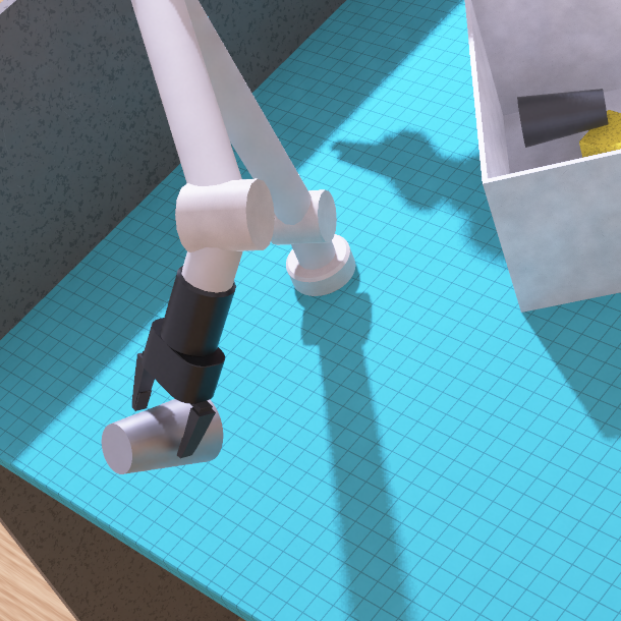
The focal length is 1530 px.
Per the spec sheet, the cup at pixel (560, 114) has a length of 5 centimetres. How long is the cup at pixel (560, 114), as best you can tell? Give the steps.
Physical size ~ 5.0 cm, as given
No estimate is needed, so the answer is 5.0 cm.
